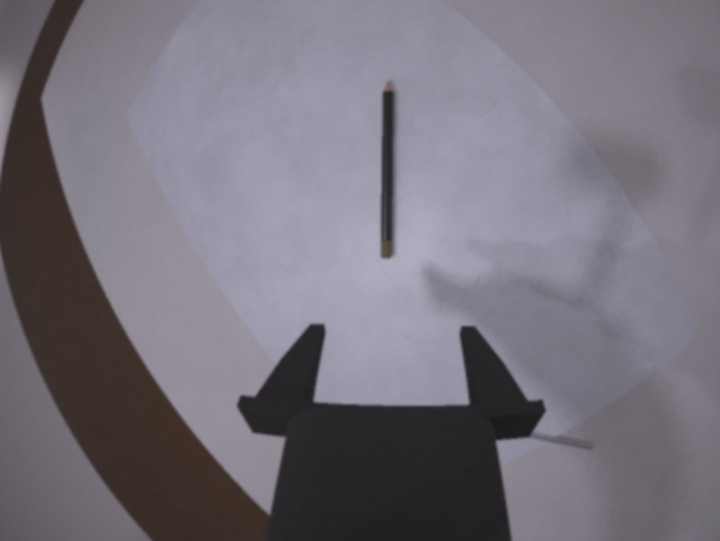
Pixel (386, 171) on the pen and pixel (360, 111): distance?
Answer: 55mm
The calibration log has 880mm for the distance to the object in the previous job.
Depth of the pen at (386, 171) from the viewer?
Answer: 236mm
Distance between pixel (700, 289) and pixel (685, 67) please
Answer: 174mm
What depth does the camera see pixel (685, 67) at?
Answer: 142mm
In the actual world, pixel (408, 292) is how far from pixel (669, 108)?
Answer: 250mm
